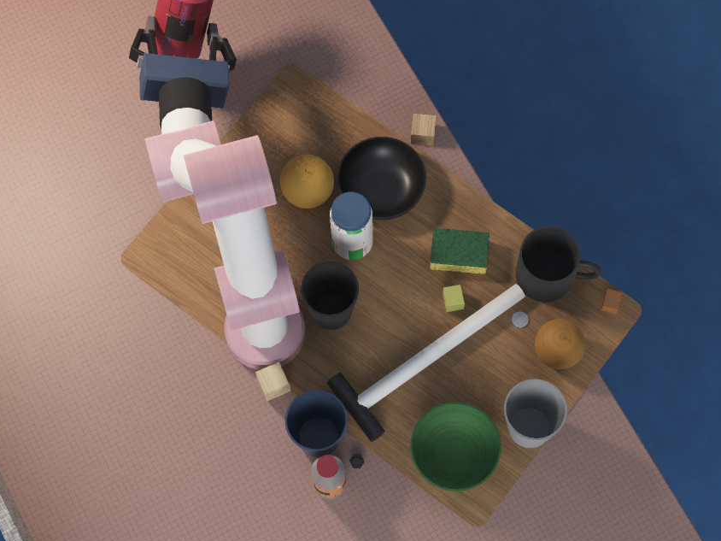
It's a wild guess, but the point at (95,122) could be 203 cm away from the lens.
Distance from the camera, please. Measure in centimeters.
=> 272 cm
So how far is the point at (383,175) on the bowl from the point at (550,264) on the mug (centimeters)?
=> 29 cm
